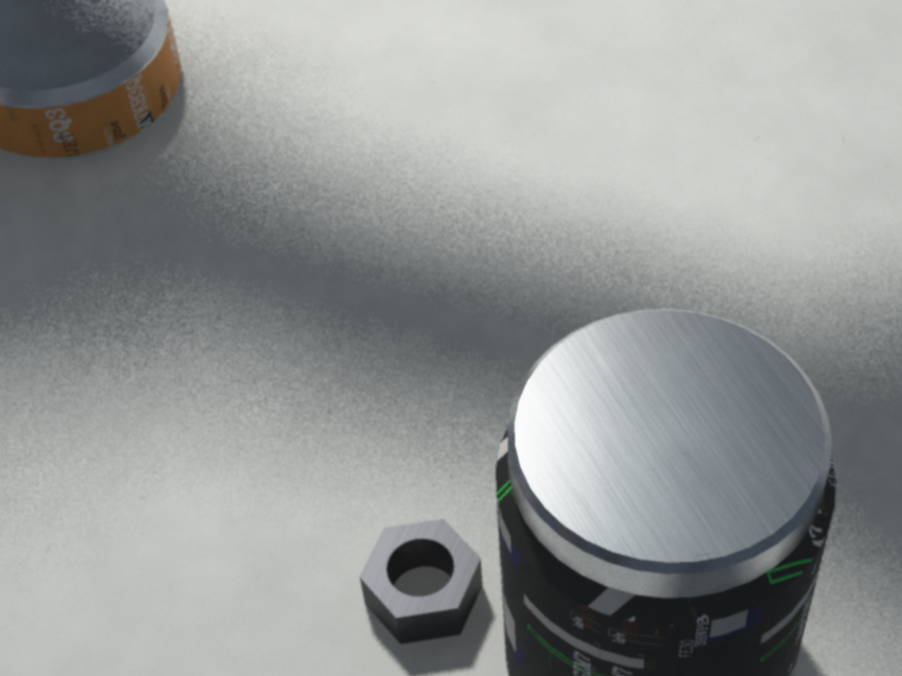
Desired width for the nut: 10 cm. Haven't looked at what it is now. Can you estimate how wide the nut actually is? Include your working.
Distance from the camera ~ 49.5 cm
Edges: (362, 590), (481, 571)
Size in the image = sqrt((481 - 362)**2 + (590 - 571)**2) = 121 px
Focal length ~ 1640 px
Real size = distance from the camera * size in the image / focal length = 49.5 * 121 / 1640 = 3.7 cm
